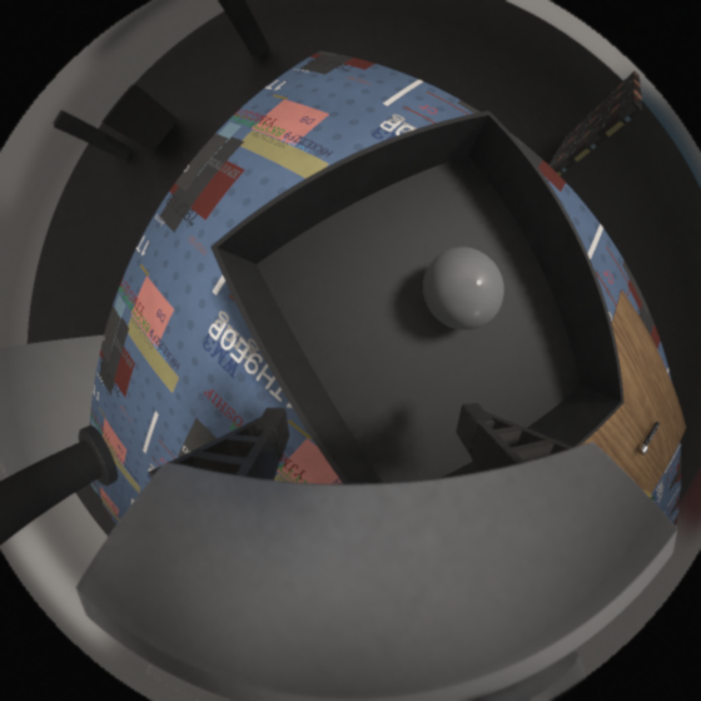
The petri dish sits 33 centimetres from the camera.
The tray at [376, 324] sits 14.5 centimetres from the camera.
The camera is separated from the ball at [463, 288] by 9.8 centimetres.
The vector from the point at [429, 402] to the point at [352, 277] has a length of 8.9 centimetres.
